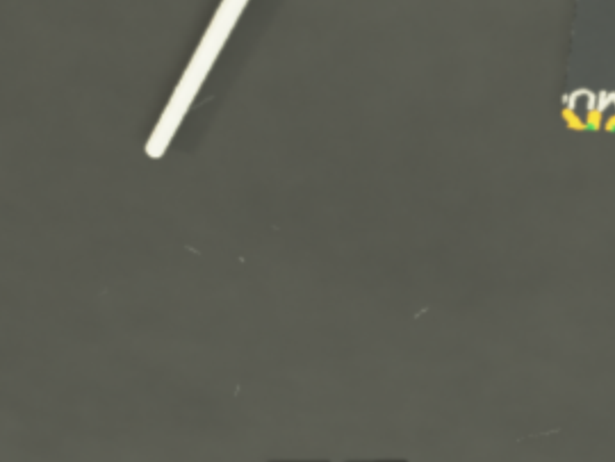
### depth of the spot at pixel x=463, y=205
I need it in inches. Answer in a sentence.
The camera is separated from the spot at pixel x=463, y=205 by 11.8 inches.

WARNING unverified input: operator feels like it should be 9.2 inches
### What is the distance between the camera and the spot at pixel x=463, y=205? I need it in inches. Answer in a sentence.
Measured from the camera, the spot at pixel x=463, y=205 is 11.8 inches away.

